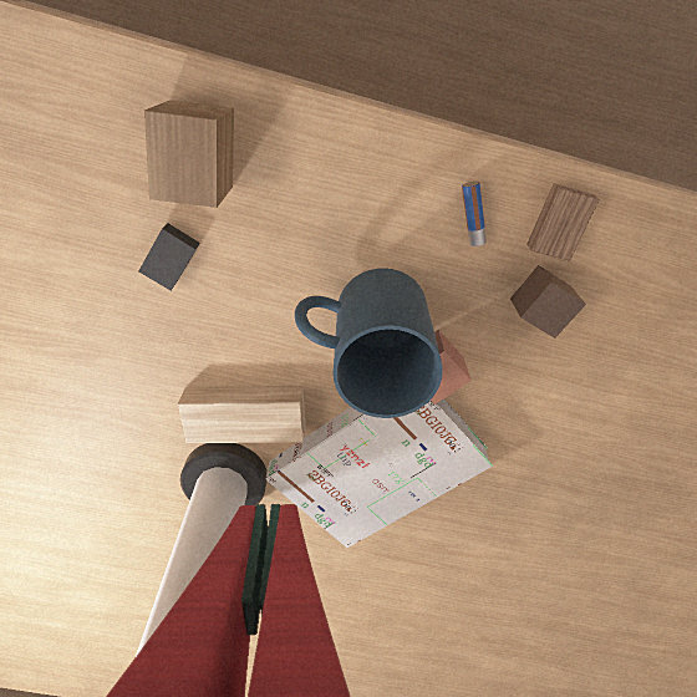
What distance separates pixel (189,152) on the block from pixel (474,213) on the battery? 221 millimeters
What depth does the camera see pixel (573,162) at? 444 millimeters
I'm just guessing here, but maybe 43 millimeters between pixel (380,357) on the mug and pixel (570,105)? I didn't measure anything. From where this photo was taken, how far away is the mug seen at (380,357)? 510 millimeters
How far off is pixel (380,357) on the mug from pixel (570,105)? 901 millimeters
